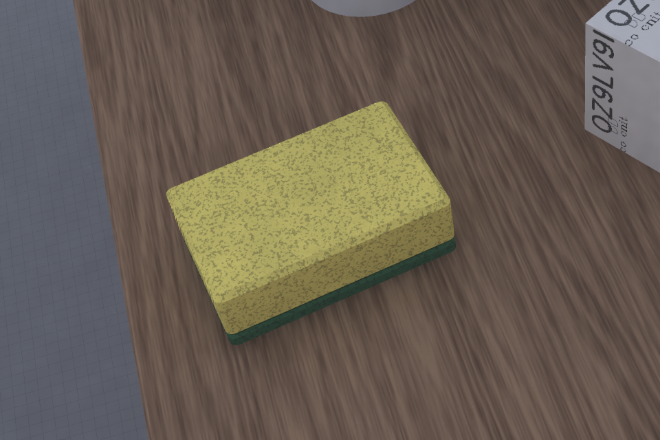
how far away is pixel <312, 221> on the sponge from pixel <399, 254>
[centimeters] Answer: 3.3
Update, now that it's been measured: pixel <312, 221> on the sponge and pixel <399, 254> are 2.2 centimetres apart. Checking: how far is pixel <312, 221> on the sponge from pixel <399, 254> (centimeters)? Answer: 2.2
